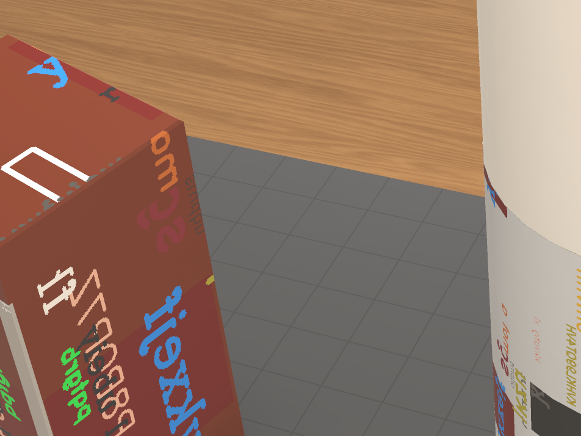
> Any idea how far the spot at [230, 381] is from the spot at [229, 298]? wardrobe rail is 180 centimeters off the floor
Approximately 8.4 centimeters
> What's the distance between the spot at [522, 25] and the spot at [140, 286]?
Approximately 16.3 centimeters
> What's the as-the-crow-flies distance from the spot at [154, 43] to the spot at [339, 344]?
Approximately 138.7 centimeters
